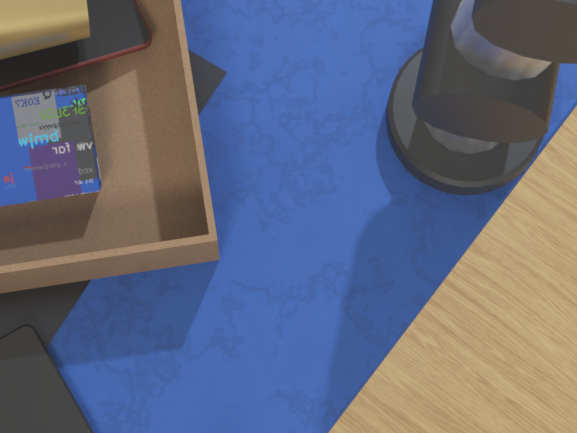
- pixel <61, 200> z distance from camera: 1.4 m.
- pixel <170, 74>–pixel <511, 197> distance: 0.8 m.
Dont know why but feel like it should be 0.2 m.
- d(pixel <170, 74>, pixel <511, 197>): 0.8 m.
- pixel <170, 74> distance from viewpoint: 1.4 m.
